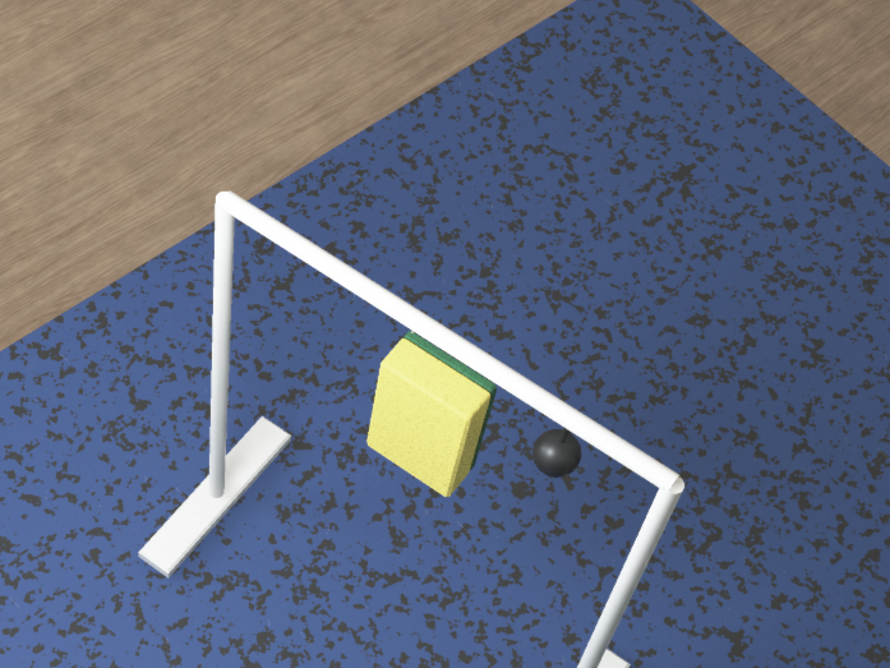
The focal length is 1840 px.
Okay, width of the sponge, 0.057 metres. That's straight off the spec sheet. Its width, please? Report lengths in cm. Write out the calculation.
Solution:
True size = 5.7 cm (given)
So the width is 5.7 cm.
